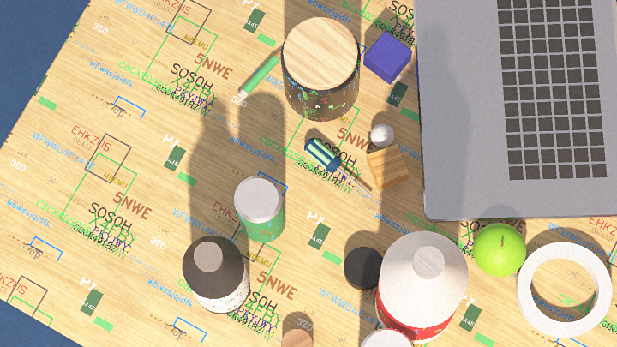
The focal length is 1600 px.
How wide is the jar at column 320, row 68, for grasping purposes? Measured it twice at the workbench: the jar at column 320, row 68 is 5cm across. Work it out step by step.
Real size = 5.0 cm (as stated)
Answer: 5.0 cm
